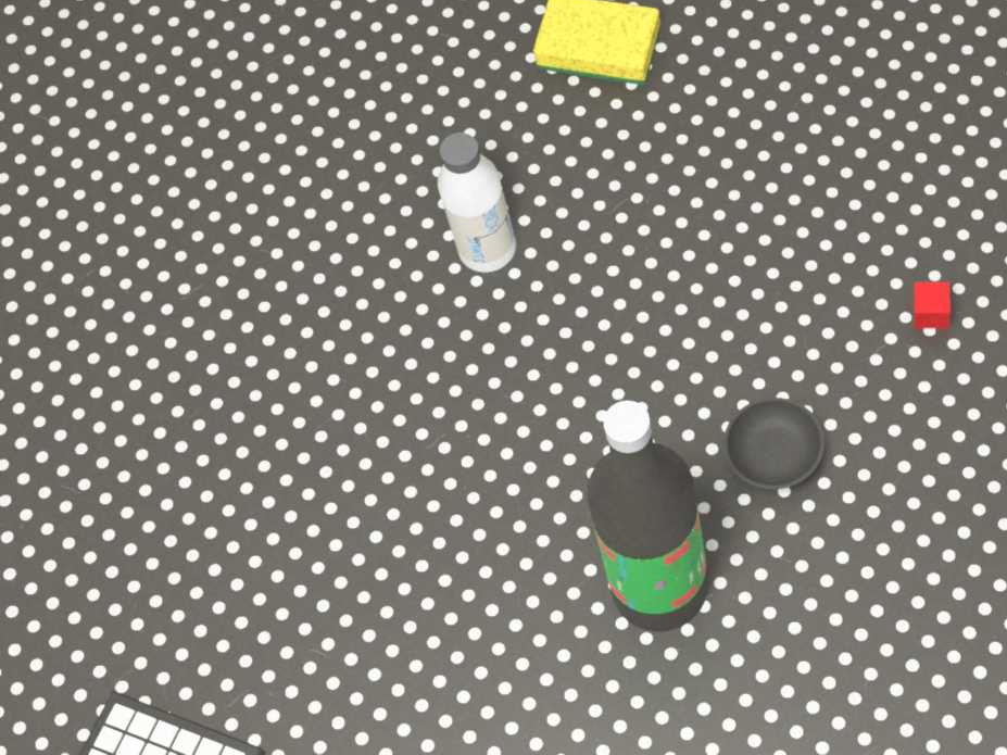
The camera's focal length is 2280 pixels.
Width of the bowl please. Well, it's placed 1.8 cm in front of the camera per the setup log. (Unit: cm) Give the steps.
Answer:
1.8 cm can't be right, so I'll go by the picture.
Depth ≈ 180.3 cm
Edges: (724, 443), (823, 443)
Span in the image = 823 - 724 = 99 px
Actual span = depth · span in the image / focal length = 180.3 · 99 / 2280 = 7.8 cm
